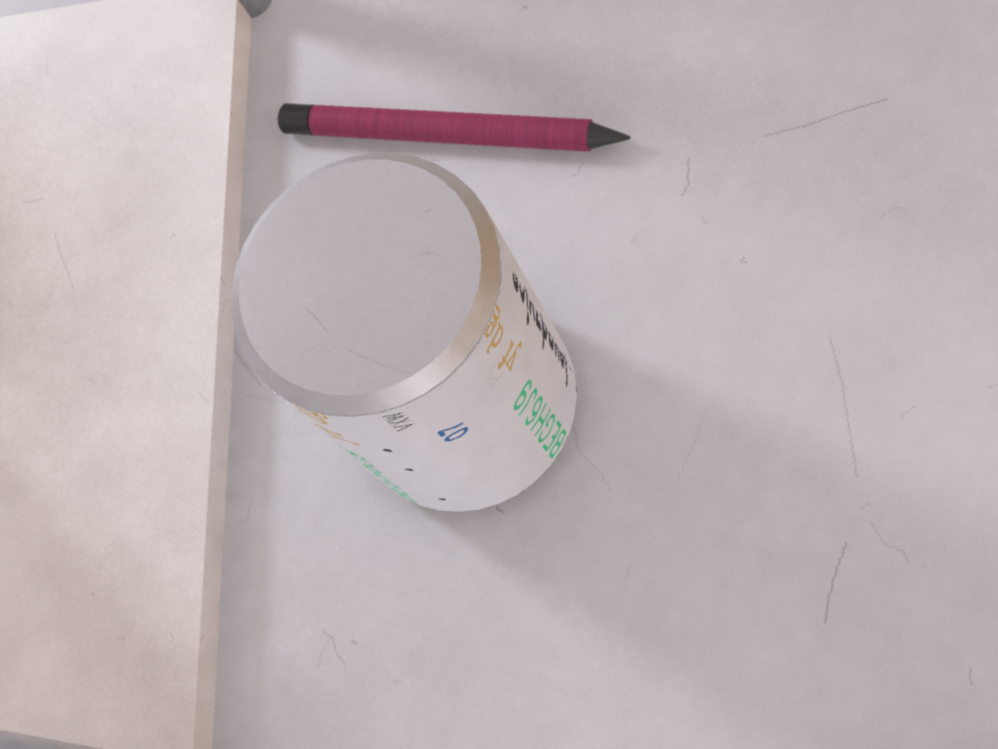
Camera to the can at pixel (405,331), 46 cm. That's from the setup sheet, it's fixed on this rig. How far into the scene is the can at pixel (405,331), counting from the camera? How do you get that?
Distance ≈ 46.0 cm, as given
There's nothing to calculate: the depth is 46.0 cm.
